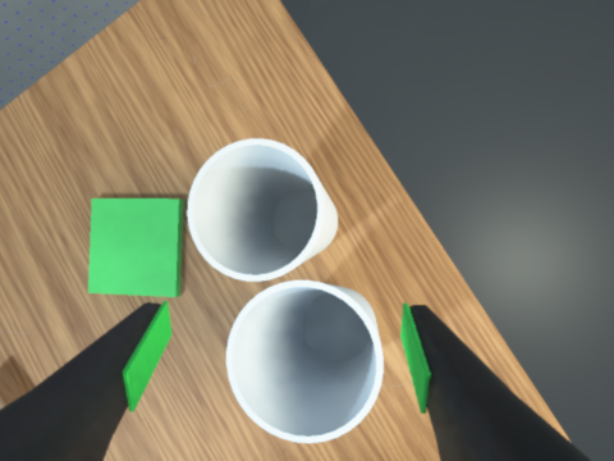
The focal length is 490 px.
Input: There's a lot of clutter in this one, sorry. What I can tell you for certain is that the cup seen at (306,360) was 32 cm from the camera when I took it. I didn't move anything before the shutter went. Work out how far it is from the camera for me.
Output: 32 cm
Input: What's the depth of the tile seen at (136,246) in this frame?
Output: 36.8 cm
